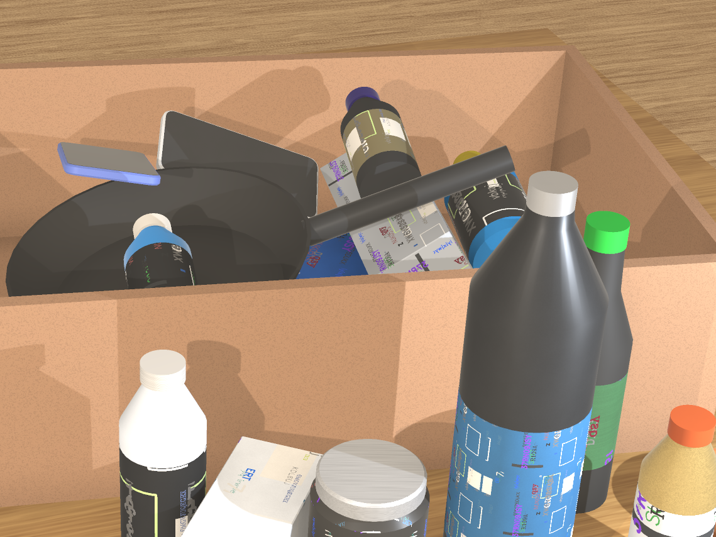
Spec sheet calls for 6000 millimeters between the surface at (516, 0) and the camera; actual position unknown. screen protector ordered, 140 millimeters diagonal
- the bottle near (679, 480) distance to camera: 1094 millimeters
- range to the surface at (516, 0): 4192 millimeters
